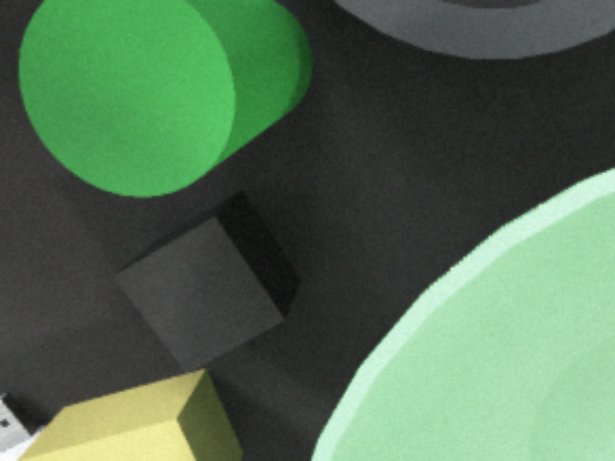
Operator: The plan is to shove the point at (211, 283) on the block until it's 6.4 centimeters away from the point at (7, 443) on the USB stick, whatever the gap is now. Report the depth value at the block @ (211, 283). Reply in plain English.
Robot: Relative to the camera, the block @ (211, 283) sits at a depth of 15.1 centimeters.
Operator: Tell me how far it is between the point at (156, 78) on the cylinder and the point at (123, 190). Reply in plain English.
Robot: In the real scene, the point at (156, 78) on the cylinder and the point at (123, 190) are separated by 1.4 centimeters, point to point.
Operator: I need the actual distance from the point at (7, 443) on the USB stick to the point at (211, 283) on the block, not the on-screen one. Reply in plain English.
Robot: Measured point to point, the point at (7, 443) on the USB stick and the point at (211, 283) on the block are 7.9 centimeters apart.
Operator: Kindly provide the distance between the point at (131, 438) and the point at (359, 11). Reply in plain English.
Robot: Measured point to point, the point at (131, 438) and the point at (359, 11) are 10 centimeters apart.
